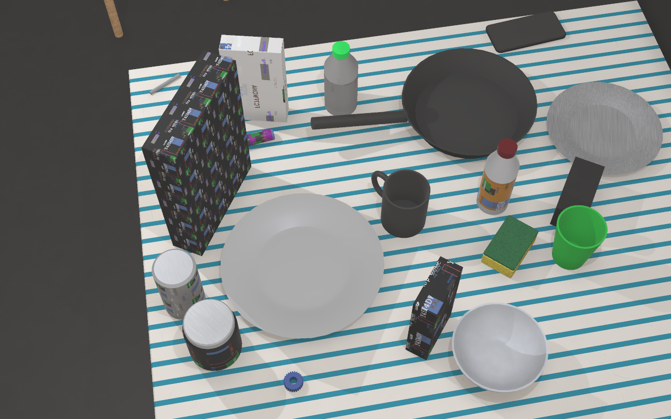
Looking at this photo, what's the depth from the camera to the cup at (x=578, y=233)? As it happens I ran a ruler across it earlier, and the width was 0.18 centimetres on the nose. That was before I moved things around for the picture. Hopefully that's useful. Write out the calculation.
0.18 centimetres can't be right, so I'll go by the picture.
Physical size: about 10.5 cm
Edge pixels: (553, 259), (596, 210)
Apparent size = sqrt((596 - 553)^2 + (259 - 210)^2) = 65 px
Focal length: about 900 px
Distance = focal length * physical size / apparent size = 900 * 10.5 / 65 = 145.4 cm
